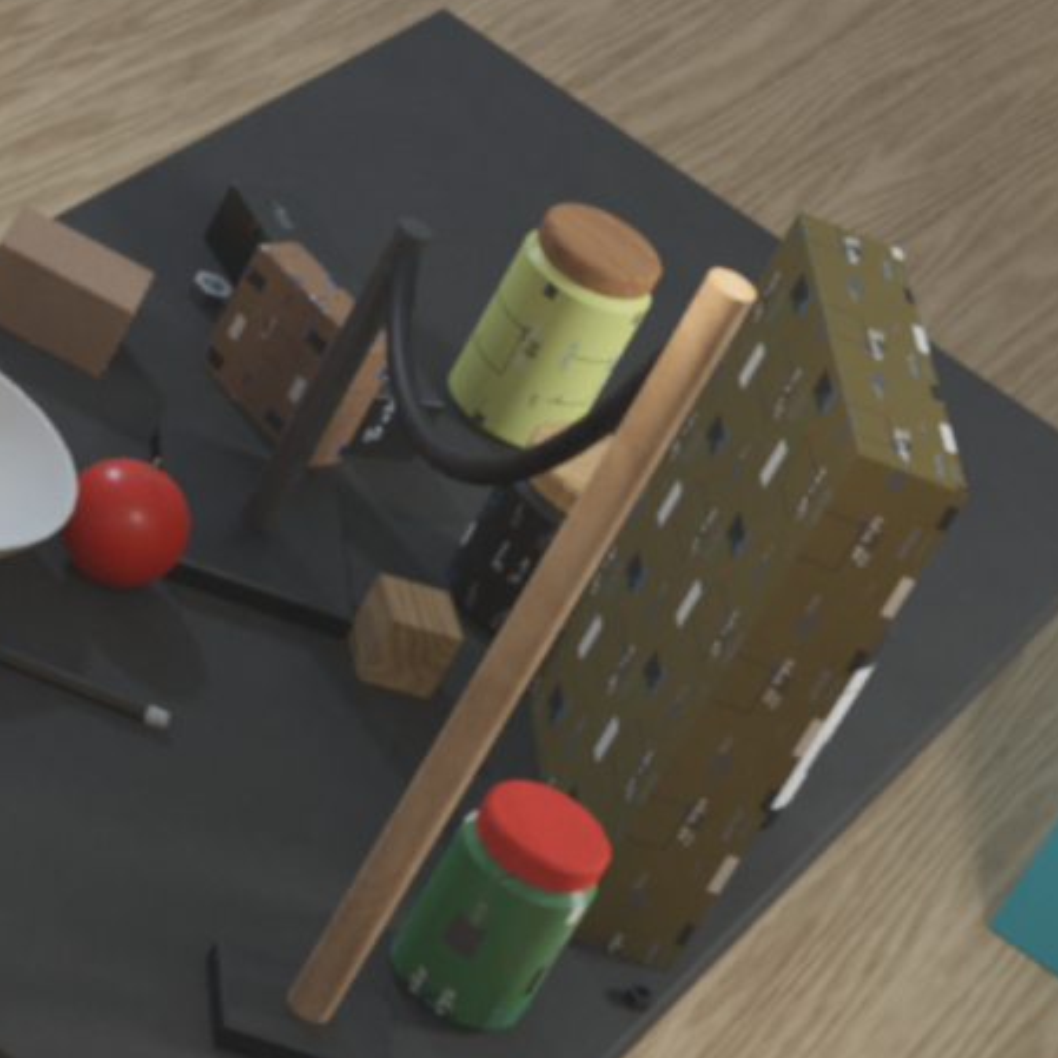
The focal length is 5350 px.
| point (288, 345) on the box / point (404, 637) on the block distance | 21 centimetres. |
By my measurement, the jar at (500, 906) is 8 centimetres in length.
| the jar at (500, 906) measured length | 8 centimetres. |
